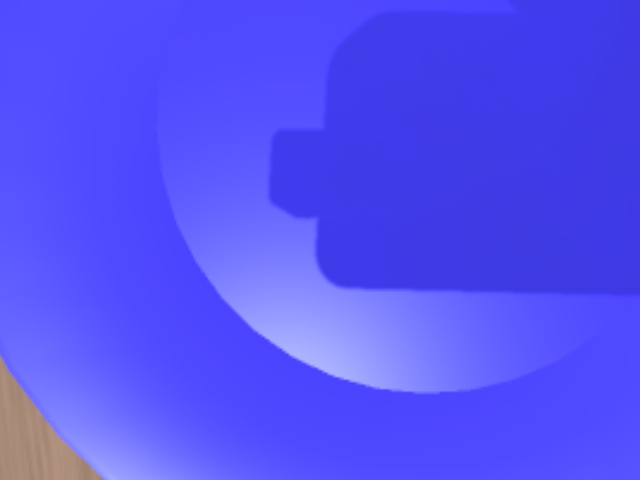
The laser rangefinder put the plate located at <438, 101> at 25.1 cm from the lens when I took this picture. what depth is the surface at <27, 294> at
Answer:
around 26.7 cm
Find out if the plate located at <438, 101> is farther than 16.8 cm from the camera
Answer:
yes
